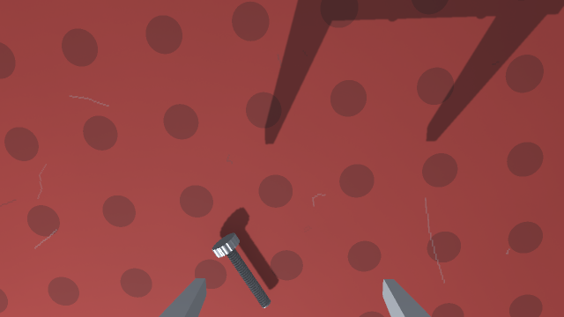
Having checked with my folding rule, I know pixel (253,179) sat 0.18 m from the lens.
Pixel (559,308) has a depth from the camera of 0.19 m.
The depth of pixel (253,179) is 0.18 m.
